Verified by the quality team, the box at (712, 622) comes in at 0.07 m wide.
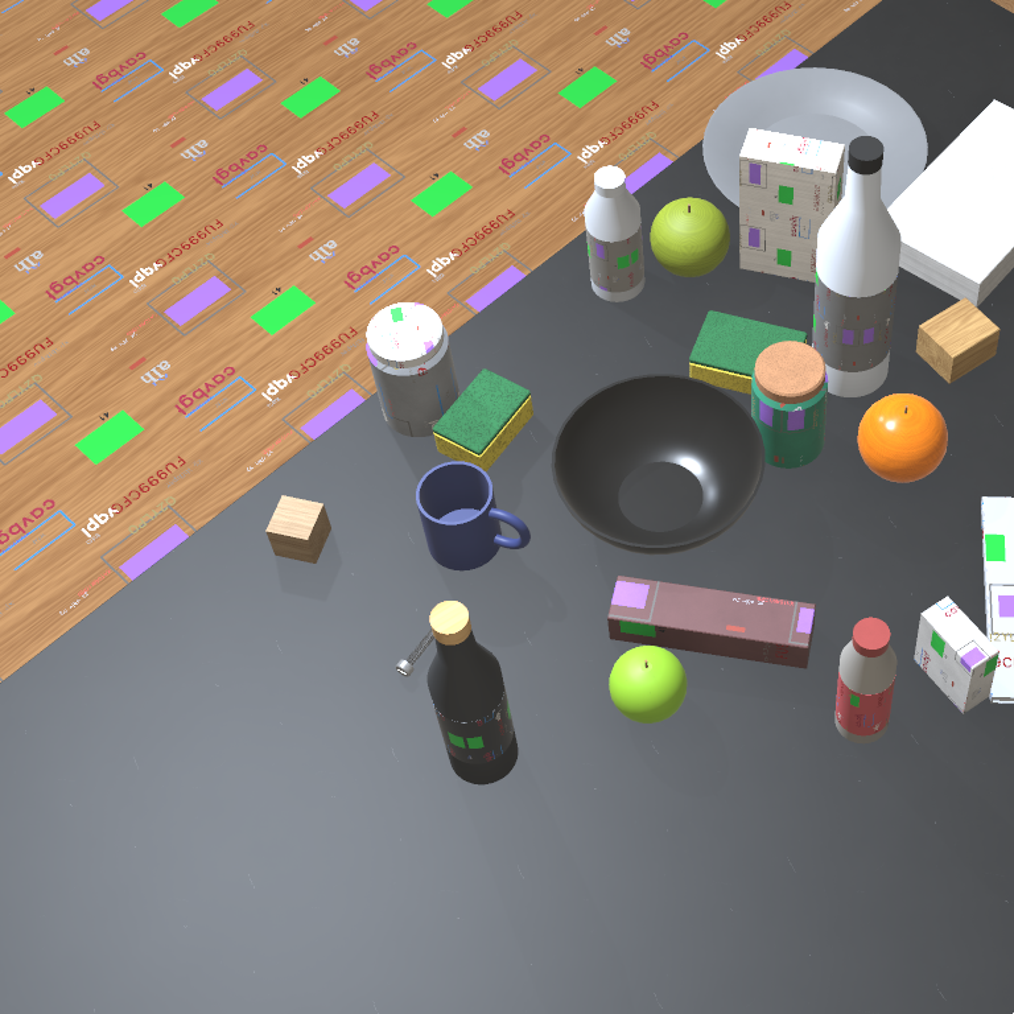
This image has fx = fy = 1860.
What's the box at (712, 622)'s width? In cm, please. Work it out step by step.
True size: about 7.0 cm (from the question)
Answer: 7.0 cm
